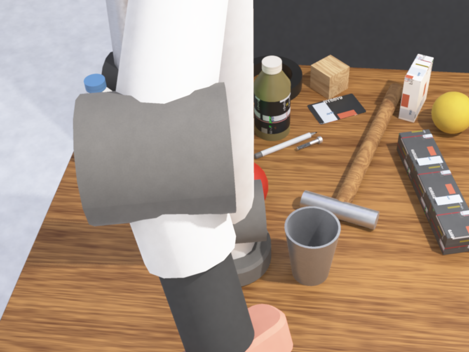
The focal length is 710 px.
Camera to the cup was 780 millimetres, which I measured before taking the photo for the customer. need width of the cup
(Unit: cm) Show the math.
Distance ~ 78.0 cm (as stated)
Edge pixels: (286, 239), (334, 252)
Size in the image = sqrt((334 - 286)**2 + (252 - 239)**2) = 50 px
Real size = distance * size in the image / focal length = 78.0 * 50 / 710 = 5.5 cm
